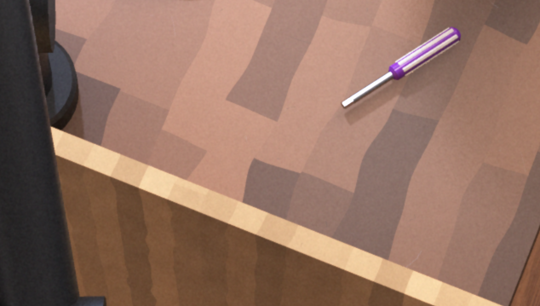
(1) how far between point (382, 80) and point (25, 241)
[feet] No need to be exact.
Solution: approx 2 ft
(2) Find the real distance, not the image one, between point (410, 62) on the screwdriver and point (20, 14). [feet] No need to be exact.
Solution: approx 2 ft
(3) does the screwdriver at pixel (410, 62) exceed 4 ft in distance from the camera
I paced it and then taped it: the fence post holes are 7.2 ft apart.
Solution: Yes.
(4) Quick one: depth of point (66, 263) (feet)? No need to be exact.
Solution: Roughly 5 ft.
